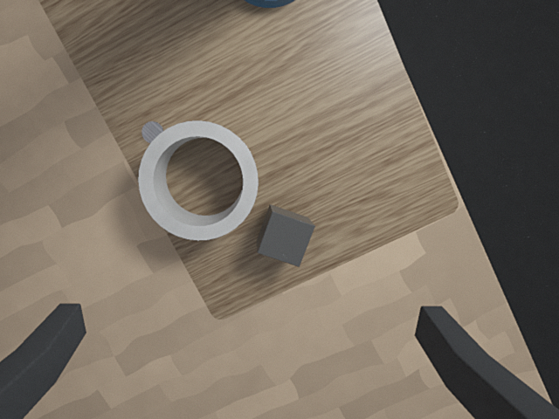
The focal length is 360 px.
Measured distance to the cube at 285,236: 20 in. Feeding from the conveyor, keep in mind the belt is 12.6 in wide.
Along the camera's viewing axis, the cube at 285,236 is 20 in out.
